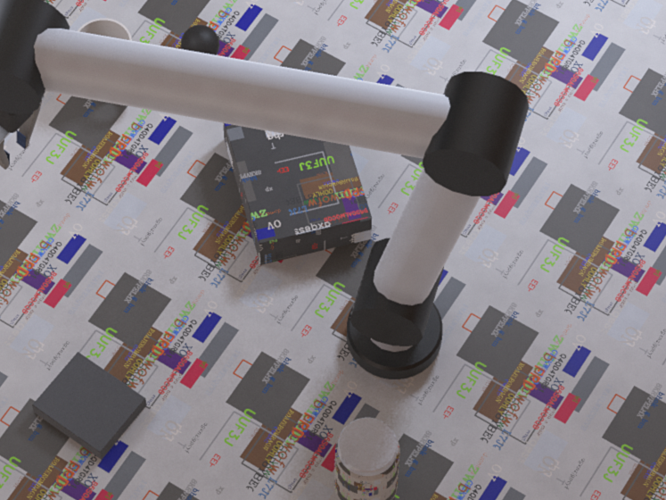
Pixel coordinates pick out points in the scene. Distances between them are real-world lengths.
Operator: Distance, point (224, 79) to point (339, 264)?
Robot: 0.62 m
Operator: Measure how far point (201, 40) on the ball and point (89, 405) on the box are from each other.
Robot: 0.58 m
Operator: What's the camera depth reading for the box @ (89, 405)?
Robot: 3.3 m
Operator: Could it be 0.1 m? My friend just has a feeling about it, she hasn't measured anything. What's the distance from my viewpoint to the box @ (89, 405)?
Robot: 3.3 m
